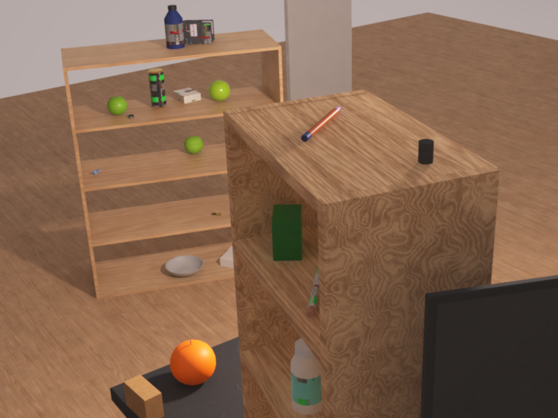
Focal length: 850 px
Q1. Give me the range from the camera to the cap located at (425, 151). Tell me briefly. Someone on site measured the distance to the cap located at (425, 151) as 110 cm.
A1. It's 110 cm away.

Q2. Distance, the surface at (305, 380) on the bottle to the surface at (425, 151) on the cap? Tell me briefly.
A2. Straight line: 43.1 cm.

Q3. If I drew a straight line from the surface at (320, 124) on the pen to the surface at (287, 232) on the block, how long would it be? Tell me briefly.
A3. It comes to 18.8 cm.

